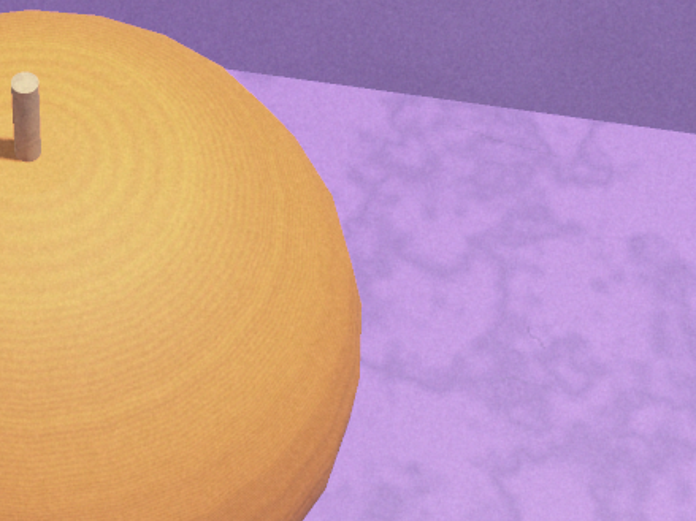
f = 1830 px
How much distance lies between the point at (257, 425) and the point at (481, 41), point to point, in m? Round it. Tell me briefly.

Just about 0.09m.

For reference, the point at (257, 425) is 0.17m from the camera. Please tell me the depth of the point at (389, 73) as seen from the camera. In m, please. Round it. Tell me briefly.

0.25m from the camera.

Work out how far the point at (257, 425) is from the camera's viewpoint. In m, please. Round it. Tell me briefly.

0.17m, going by the figure you gave.

